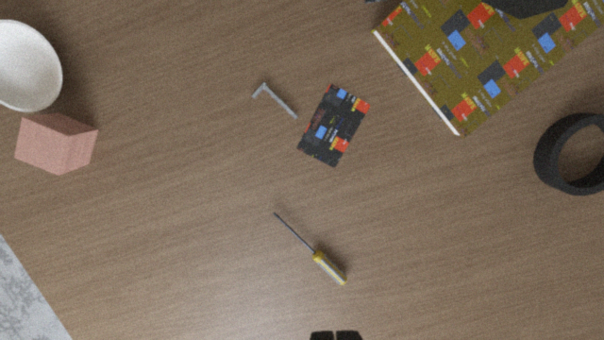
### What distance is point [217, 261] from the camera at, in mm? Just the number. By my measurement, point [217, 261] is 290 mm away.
290

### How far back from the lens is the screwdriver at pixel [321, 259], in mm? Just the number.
278

